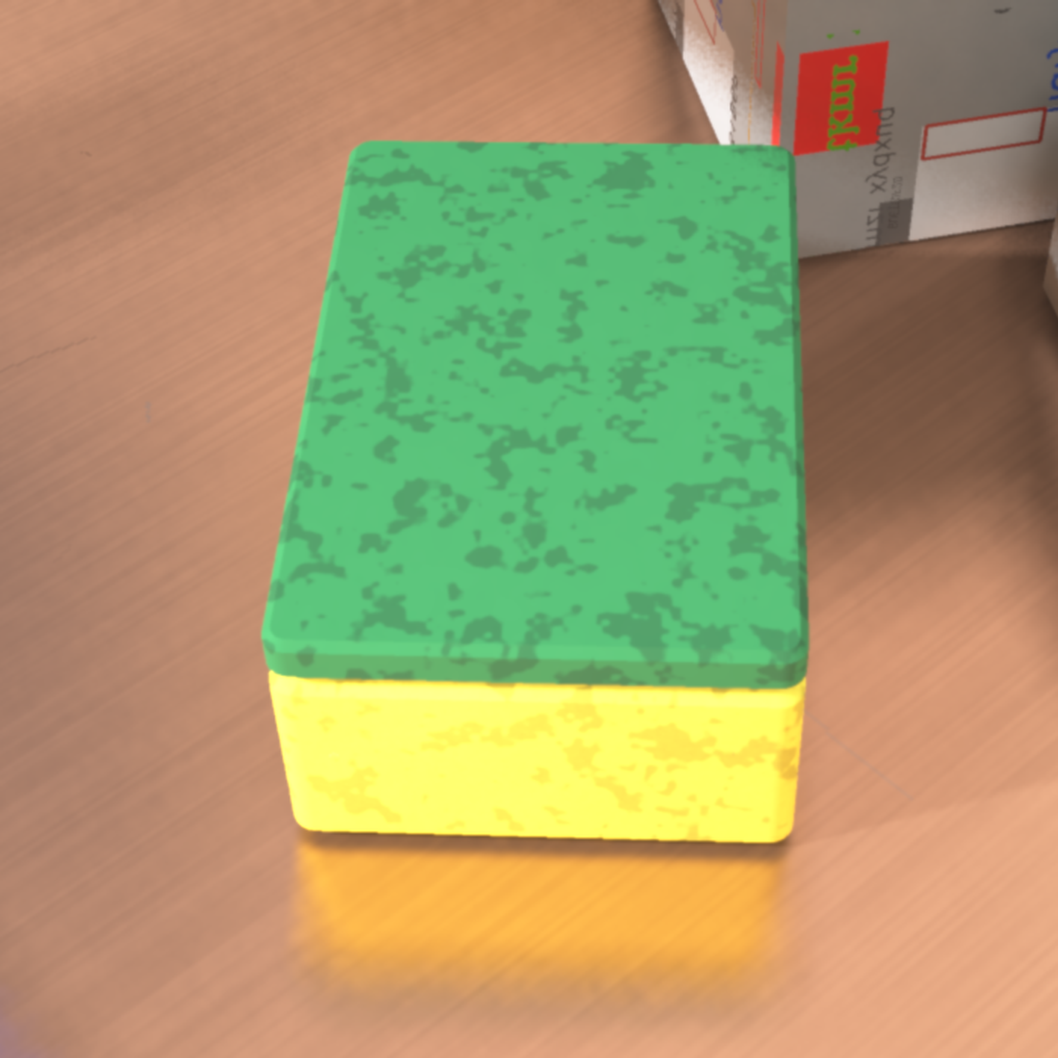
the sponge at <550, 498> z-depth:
9.6 inches
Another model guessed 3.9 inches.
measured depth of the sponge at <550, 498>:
9.6 inches
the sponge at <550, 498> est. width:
2.2 inches
